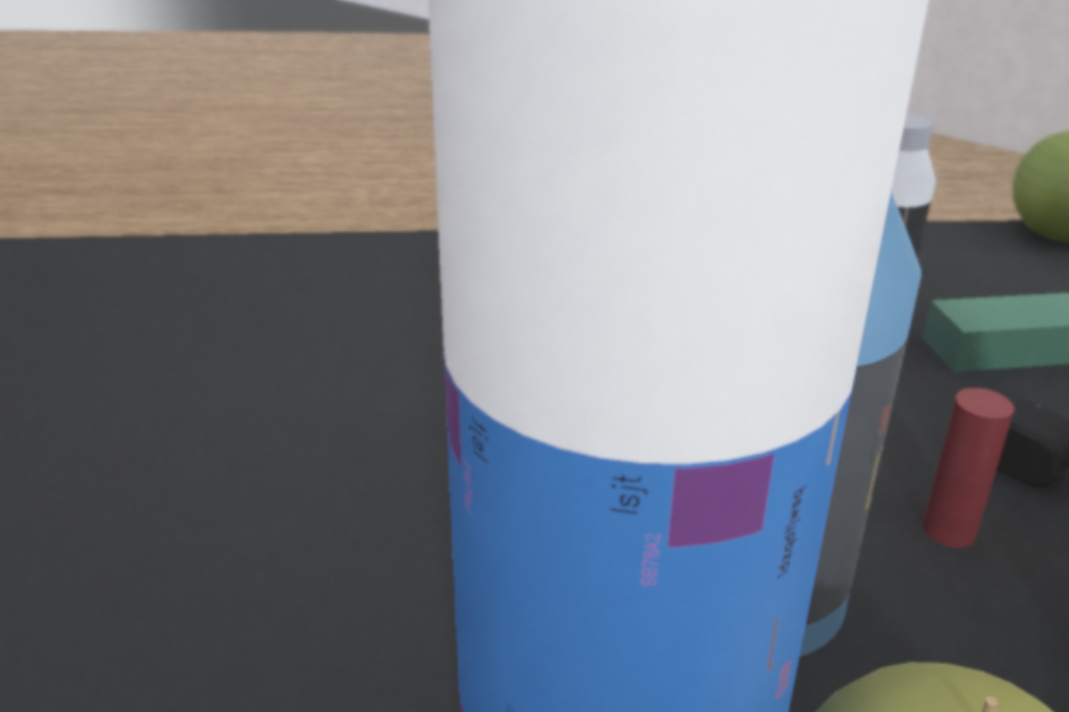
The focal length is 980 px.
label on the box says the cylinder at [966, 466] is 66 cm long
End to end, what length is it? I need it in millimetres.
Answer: That 66 cm doesn't fit this picture. I'd estimate 66 millimeters.
